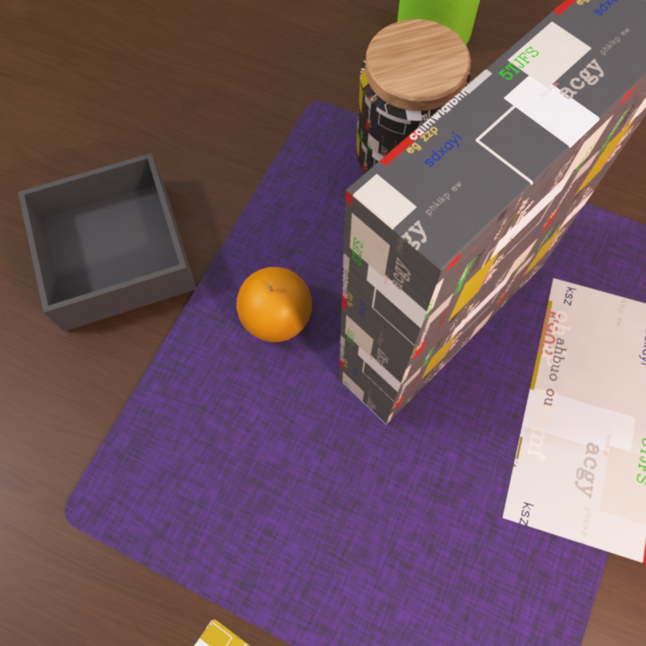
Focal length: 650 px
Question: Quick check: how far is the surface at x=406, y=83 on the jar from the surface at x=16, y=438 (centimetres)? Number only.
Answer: 41.2

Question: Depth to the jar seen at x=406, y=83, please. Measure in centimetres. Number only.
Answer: 48.5

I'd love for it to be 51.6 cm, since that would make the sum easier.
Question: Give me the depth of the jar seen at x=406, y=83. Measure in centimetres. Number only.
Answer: 48.5

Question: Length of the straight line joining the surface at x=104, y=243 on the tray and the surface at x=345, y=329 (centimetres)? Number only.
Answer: 27.4

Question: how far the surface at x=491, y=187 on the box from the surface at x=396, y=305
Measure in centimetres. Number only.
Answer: 7.7

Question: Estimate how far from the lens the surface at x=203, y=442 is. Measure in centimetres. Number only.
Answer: 51.2

